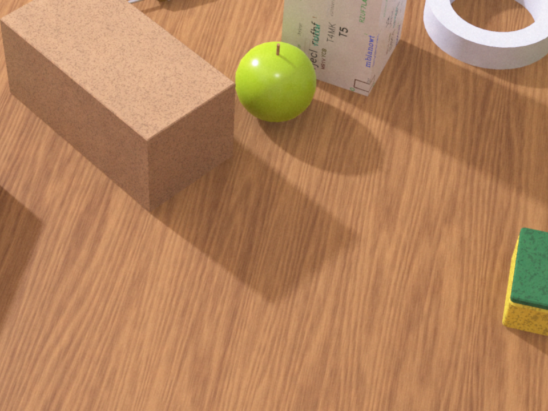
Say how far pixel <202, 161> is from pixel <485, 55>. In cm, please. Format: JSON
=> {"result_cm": 25.5}
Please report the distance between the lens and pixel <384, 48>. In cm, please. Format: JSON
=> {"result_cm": 102.3}
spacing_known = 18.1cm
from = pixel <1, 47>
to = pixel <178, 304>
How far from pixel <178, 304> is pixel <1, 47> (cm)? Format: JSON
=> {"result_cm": 18.1}
